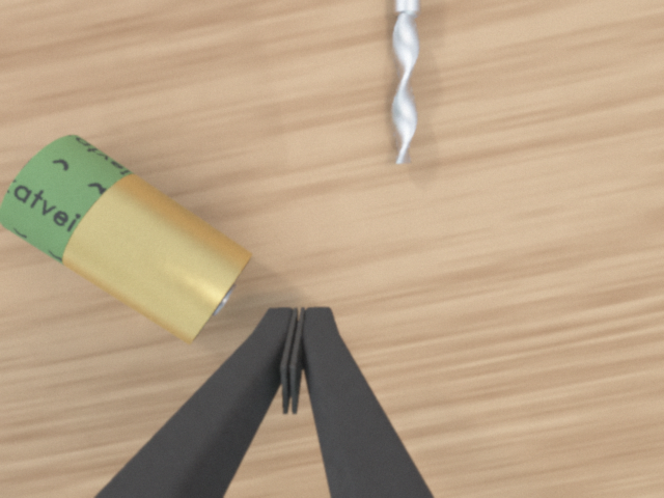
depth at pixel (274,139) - 6 inches
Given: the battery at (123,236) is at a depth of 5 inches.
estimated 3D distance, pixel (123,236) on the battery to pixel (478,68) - 4 inches
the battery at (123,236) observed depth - 5 inches
